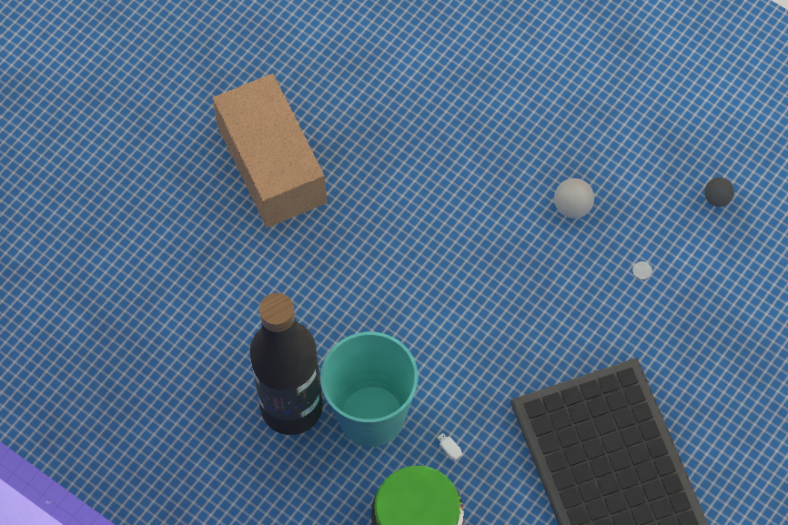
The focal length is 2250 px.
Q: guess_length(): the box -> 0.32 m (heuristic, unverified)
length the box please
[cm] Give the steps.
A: Depth ≈ 223.9 cm
Endpoints: (239, 86), (301, 213)
Size in the image = sqrt((301 - 239)^2 + (213 - 86)^2) = 141 px
Actual size = depth * size in the image / focal length = 223.9 * 141 / 2250 = 14.0 cm
